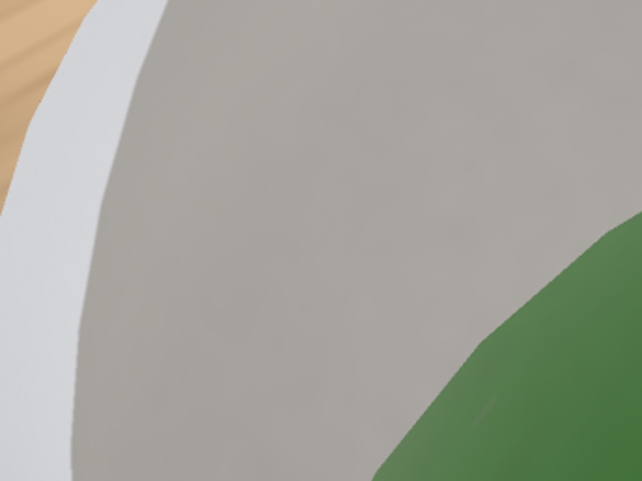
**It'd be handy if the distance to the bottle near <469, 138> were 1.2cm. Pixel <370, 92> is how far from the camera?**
3.1cm

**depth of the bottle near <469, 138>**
2.7cm

